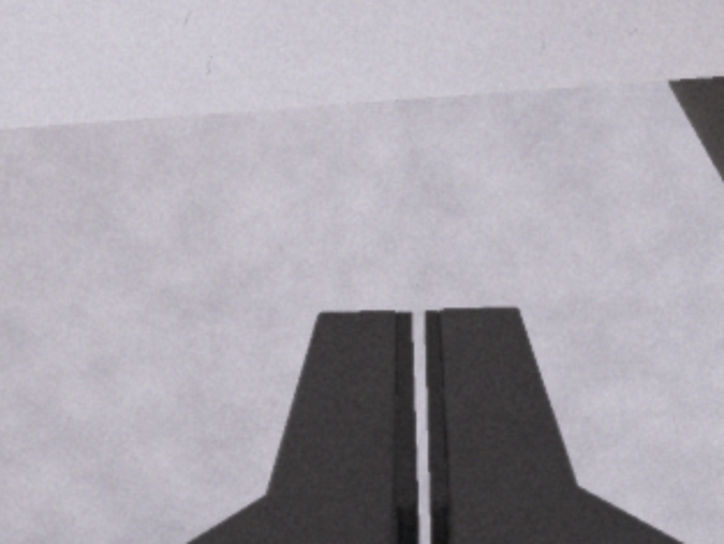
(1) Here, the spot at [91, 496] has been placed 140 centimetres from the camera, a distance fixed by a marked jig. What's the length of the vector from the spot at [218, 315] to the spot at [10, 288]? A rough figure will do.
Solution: 21 centimetres
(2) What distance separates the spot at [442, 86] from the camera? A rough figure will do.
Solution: 32 centimetres
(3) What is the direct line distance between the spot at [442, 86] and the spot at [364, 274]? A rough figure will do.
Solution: 94 centimetres
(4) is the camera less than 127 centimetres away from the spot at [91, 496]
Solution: nope
